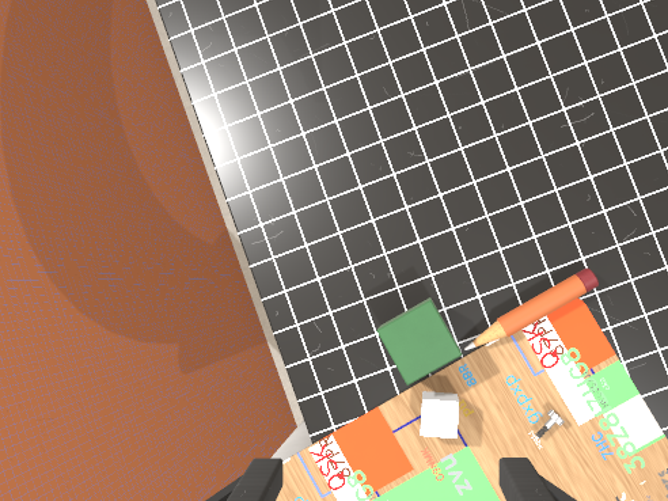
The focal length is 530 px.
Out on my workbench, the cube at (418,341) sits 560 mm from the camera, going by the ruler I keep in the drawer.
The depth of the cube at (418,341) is 560 mm.
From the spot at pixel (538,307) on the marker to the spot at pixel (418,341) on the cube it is 144 mm.
